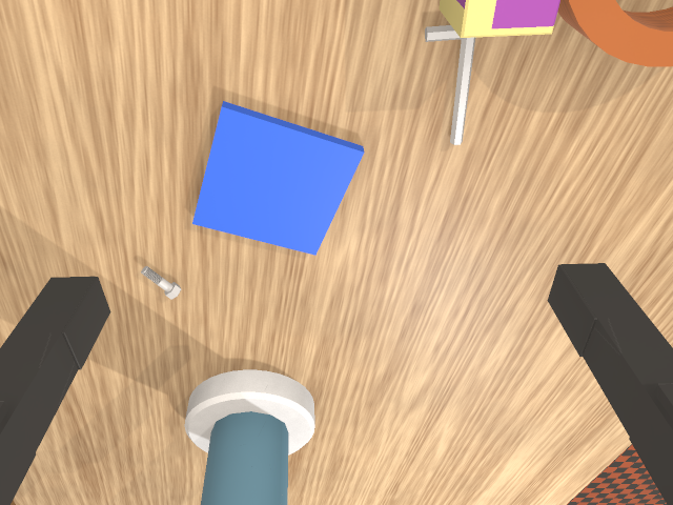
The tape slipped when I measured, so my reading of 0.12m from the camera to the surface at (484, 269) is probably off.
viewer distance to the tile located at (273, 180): 0.23m.
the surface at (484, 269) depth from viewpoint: 0.28m.
